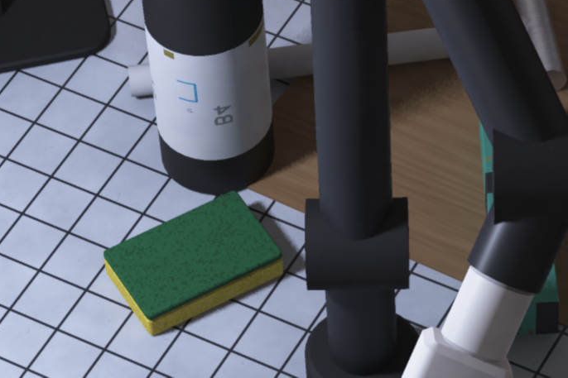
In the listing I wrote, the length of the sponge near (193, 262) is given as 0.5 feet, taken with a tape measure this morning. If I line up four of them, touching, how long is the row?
2 feet.

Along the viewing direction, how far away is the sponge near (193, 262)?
9.8 feet.

